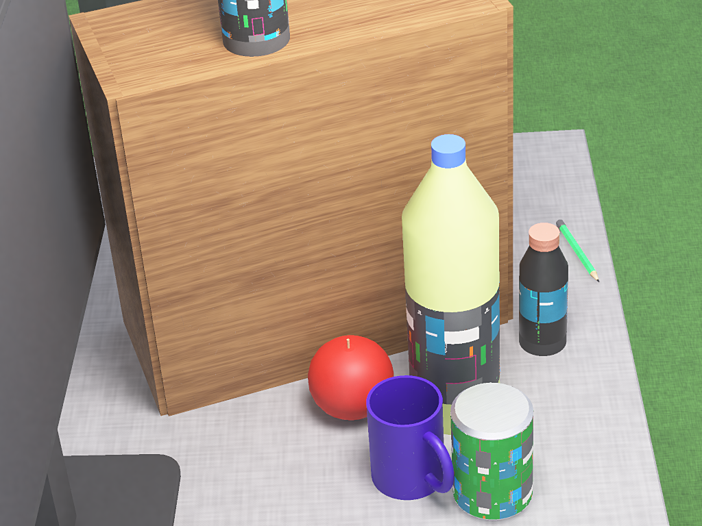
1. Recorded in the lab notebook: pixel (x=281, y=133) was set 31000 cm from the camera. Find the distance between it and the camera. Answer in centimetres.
About 159 cm, going by the photo. Is 31000 cm a typo?
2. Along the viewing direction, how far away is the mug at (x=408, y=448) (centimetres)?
Roughly 159 cm from the viewpoint.
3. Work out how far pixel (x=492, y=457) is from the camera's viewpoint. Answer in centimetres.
It's roughly 155 cm from the lens.
